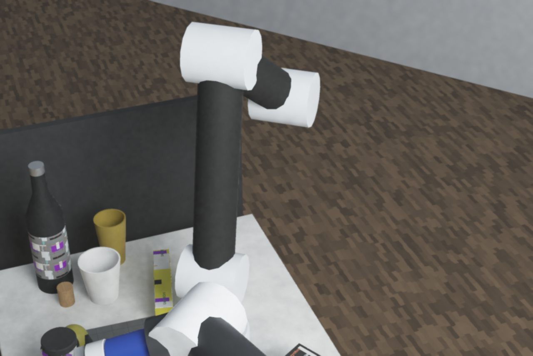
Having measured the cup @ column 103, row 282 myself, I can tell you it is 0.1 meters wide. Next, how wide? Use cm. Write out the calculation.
Physical size = 10.0 cm (given)
There's nothing to calculate: the width is 10.0 cm.
